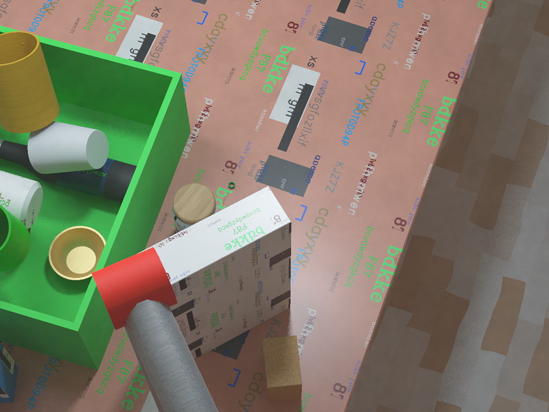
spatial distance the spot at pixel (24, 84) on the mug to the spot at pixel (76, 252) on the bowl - 0.3 m
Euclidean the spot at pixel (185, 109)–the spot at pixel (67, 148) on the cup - 0.2 m
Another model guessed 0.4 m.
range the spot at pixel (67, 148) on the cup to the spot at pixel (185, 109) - 0.2 m
